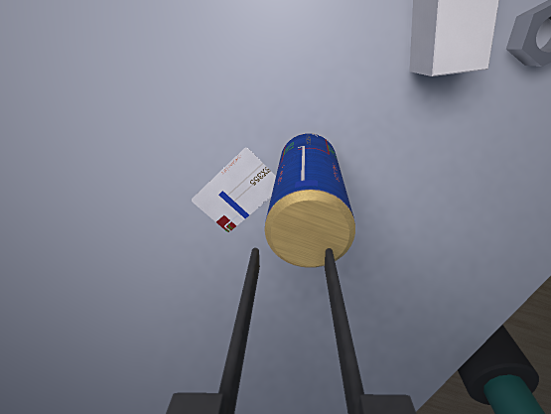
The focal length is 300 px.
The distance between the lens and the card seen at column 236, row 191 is 313 millimetres.
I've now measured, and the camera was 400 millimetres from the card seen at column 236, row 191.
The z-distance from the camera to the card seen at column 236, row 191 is 400 millimetres.
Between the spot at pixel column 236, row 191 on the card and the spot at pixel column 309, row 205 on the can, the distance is 205 millimetres.
